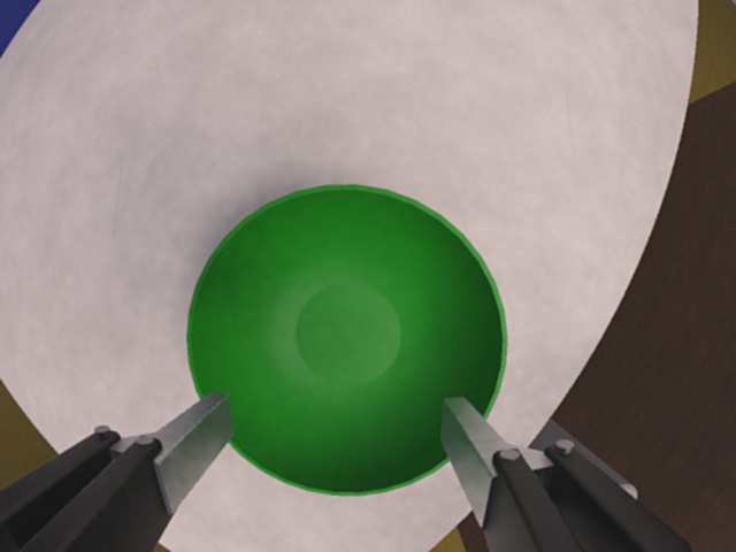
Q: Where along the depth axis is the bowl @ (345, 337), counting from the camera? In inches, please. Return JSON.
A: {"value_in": 9.2}
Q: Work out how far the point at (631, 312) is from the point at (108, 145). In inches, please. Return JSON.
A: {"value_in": 35.4}
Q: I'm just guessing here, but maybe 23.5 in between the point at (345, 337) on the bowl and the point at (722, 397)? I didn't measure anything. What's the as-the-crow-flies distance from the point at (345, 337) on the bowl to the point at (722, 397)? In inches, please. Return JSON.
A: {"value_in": 21.5}
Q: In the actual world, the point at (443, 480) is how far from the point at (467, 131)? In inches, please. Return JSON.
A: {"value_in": 10.8}
